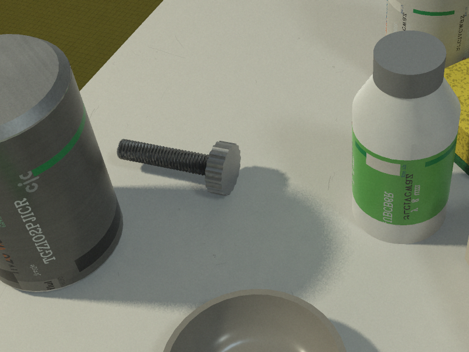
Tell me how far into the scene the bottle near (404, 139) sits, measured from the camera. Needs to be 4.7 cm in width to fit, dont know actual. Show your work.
True span ≈ 4.6 cm
Edge pixels: (352, 135), (457, 138)
Span in the image = √((457 - 352)² + (138 - 135)²) = 105 px
Focal length ≈ 750 px
Distance from the camera = focal length × true span / span in the image = 750 × 4.6 / 105 = 32.9 cm
